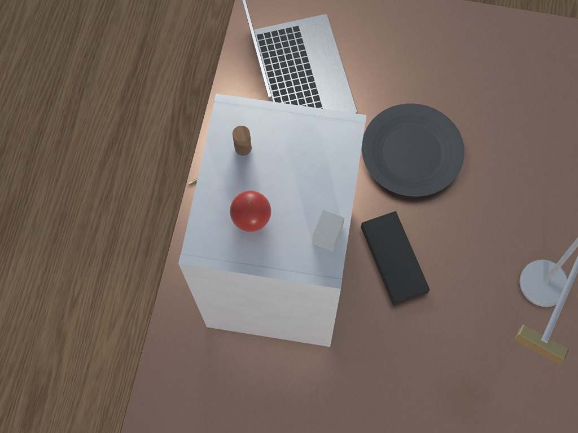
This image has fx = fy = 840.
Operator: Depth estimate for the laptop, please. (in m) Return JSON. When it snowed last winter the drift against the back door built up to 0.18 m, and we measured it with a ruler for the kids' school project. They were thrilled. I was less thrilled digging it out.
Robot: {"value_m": 2.12}
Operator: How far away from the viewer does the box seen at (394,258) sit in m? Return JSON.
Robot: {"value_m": 1.91}
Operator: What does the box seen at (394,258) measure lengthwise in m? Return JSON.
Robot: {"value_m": 0.21}
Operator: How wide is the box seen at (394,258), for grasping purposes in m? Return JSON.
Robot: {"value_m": 0.09}
